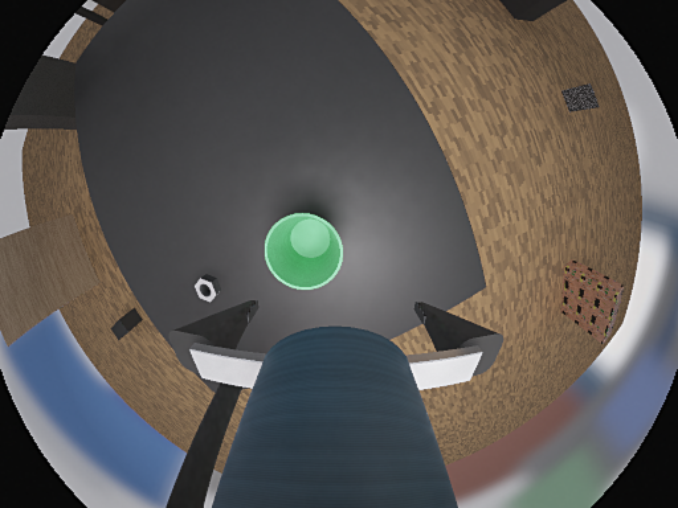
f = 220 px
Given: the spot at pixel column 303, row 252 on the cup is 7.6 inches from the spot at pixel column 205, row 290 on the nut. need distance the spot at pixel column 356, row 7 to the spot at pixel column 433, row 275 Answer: 58.4 inches
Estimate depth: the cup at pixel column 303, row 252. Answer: 12.5 inches
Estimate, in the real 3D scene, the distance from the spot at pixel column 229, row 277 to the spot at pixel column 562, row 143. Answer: 82 inches
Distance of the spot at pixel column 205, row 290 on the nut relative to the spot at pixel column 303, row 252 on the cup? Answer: 7.6 inches
